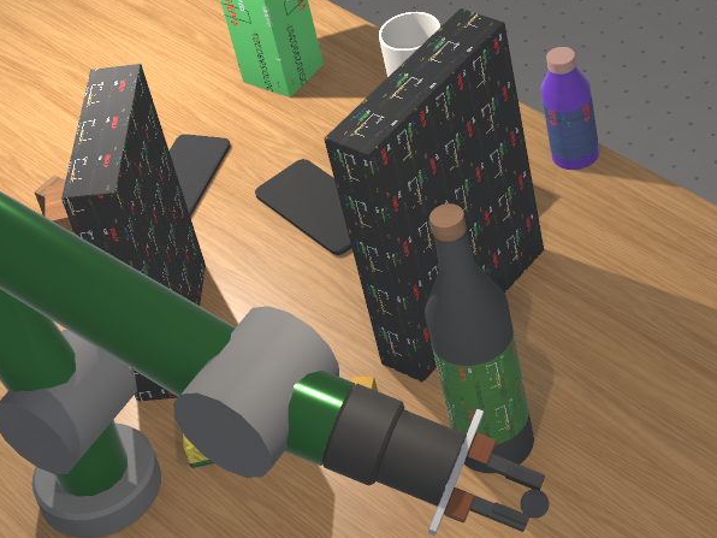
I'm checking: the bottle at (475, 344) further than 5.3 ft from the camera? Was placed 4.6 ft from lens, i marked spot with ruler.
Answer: No
